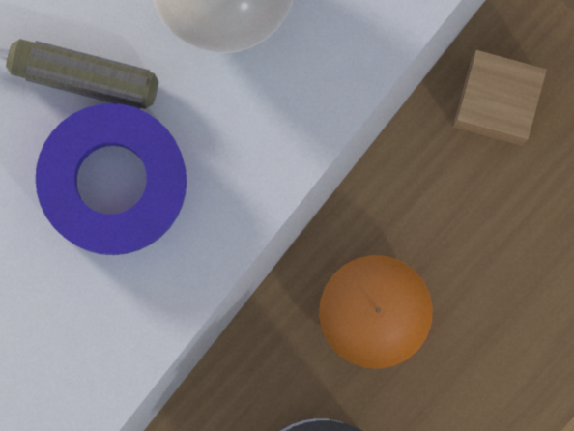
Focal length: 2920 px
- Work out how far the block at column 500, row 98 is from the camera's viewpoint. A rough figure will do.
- 5 ft, roughly.
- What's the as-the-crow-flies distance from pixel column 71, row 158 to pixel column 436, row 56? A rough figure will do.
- ~1 ft
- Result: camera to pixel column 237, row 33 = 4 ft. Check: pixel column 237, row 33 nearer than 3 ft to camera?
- No
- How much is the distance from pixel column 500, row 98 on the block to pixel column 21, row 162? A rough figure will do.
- I get 1 ft.
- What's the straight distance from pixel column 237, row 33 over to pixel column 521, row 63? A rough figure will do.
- I get 1 ft.
